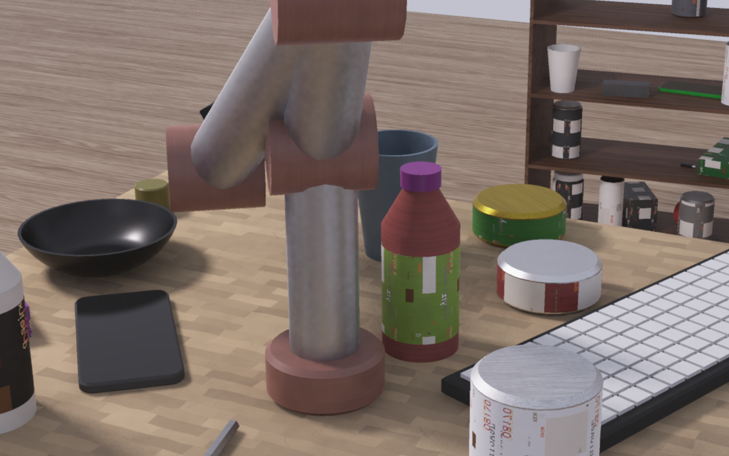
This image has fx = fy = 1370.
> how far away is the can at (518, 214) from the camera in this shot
Estimated at 1.207 m.
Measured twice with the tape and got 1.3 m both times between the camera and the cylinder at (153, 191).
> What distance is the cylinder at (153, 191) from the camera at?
The answer is 1.3 m.
